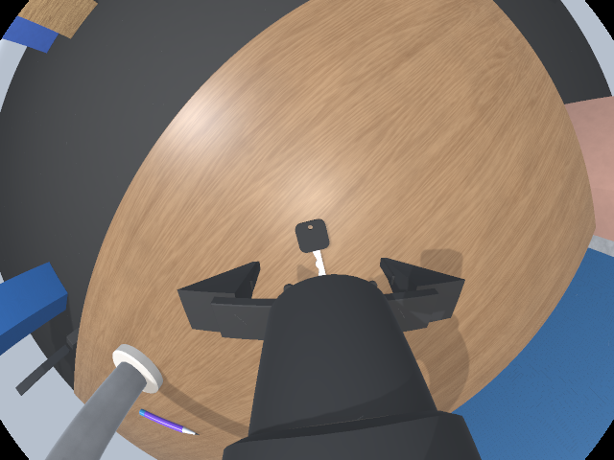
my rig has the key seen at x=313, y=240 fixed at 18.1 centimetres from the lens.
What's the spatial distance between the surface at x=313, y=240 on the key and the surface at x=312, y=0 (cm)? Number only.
23.6

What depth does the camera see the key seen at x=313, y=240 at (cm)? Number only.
18.1

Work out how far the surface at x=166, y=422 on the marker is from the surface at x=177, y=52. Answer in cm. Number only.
129.6

